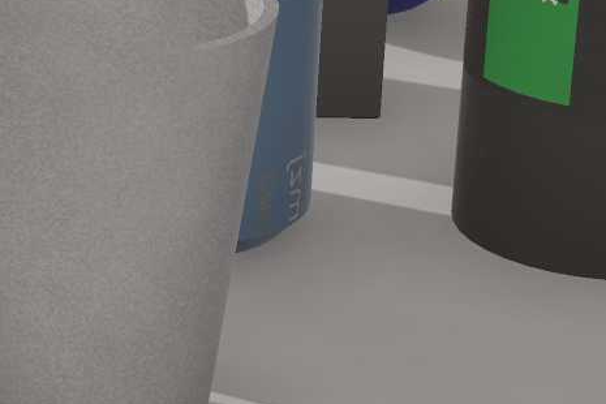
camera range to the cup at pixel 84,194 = 0.53 meters
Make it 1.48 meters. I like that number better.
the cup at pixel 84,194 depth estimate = 0.53 meters
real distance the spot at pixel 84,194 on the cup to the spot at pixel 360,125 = 0.25 meters
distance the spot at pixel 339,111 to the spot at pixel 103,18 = 0.2 meters
